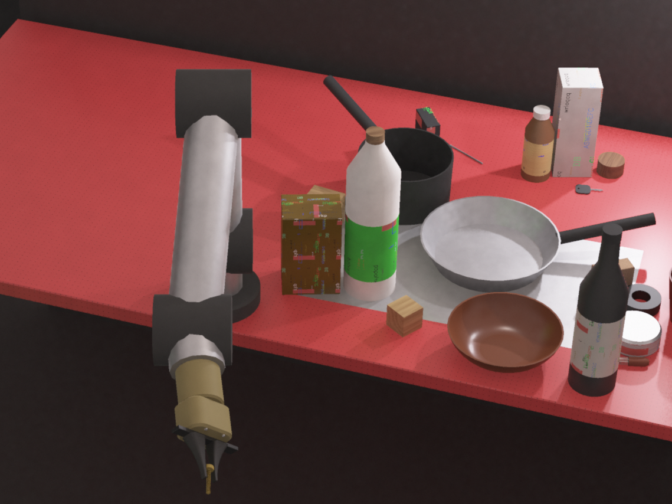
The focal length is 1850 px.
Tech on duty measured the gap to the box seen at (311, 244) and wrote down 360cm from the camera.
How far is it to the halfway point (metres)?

1.8 m

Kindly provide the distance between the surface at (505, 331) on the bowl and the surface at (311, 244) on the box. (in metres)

0.41 m

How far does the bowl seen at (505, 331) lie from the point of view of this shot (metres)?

3.59 m

